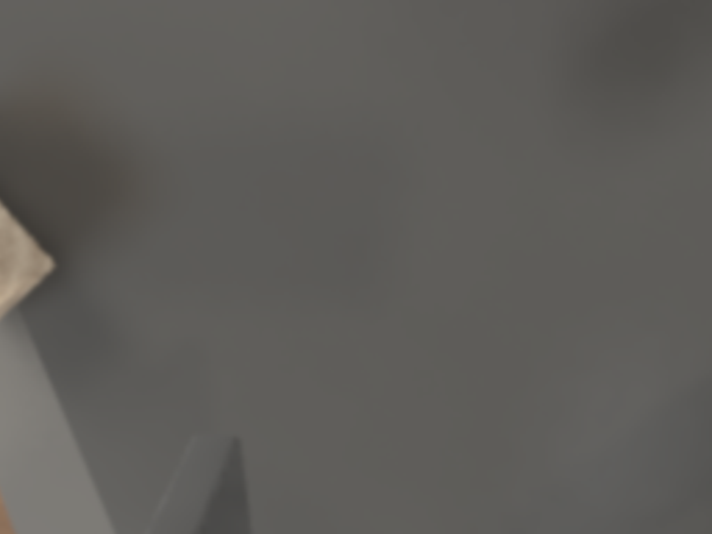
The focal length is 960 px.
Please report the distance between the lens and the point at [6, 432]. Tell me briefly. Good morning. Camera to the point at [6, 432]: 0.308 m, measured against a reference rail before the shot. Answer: It's 0.308 m away.
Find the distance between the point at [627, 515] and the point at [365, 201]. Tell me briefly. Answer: Straight line: 0.085 m.
